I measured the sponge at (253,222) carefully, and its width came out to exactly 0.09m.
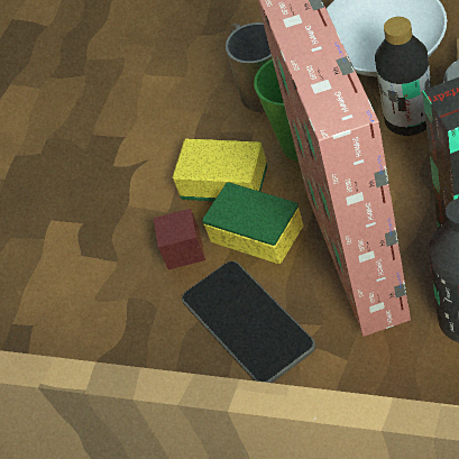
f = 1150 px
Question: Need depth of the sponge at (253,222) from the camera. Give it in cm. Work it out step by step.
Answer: Real span = 9.0 cm (from the question)
Edge pixels: (243, 251), (262, 192)
Span in pixels = sqrt((262 - 243)^2 + (251 - 192)^2) = 62 px
Depth = focal length * real span / span in pixels = 1150 * 9.0 / 62 = 166.9 cm
